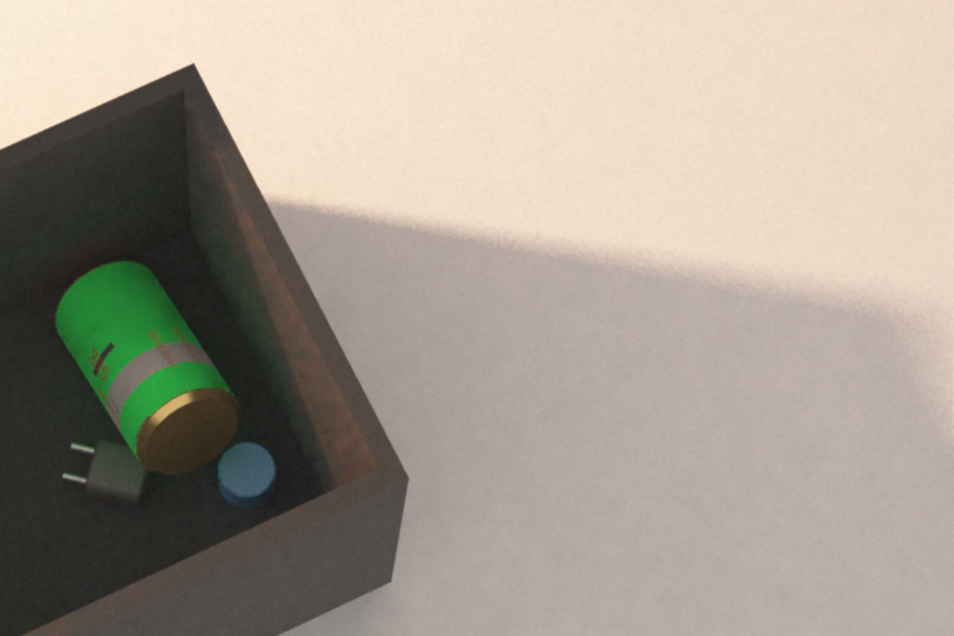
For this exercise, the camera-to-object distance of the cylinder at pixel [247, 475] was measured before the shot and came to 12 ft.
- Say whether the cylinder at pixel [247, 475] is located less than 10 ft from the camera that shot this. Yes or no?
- no
